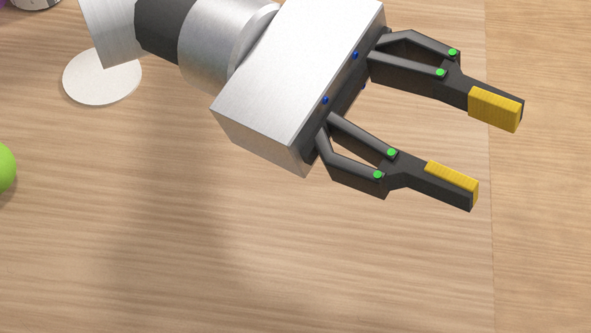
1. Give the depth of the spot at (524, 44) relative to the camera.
177.9 cm
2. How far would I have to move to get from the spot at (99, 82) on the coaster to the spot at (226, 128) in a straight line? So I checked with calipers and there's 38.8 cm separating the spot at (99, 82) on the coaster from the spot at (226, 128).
38.8 cm
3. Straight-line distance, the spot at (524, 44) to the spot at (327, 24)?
154.3 cm
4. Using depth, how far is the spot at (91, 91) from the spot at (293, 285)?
32.4 cm
